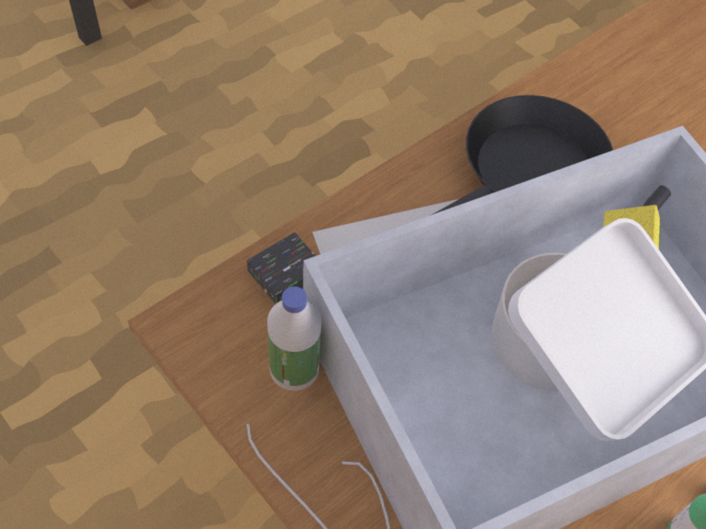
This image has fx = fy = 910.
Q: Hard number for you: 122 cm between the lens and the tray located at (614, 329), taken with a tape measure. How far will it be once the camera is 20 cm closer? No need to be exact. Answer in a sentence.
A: It works out to 102 cm.
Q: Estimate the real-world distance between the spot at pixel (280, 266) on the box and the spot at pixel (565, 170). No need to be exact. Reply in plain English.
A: Straight-line distance, the spot at pixel (280, 266) on the box to the spot at pixel (565, 170): 45 cm.
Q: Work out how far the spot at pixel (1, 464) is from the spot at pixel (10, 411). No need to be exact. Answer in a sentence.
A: As the crow flies, the spot at pixel (1, 464) to the spot at pixel (10, 411) is 12 cm.
